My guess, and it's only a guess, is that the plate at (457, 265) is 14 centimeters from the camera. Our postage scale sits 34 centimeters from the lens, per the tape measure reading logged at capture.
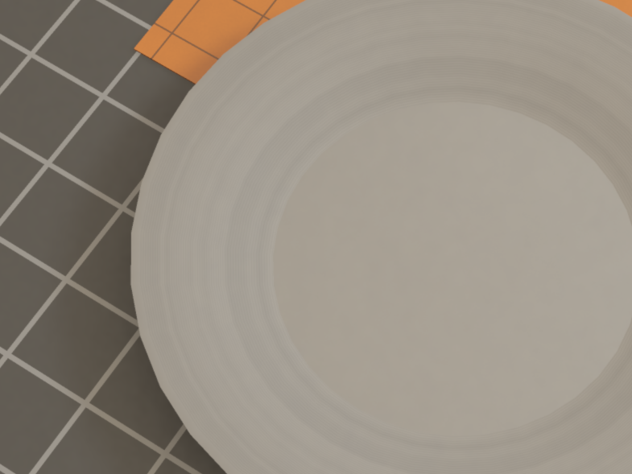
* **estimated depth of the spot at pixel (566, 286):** 64 centimeters.
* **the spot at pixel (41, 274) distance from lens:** 65.7 centimeters.
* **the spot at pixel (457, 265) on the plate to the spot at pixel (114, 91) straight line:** 15.6 centimeters.
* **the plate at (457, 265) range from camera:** 64.6 centimeters.
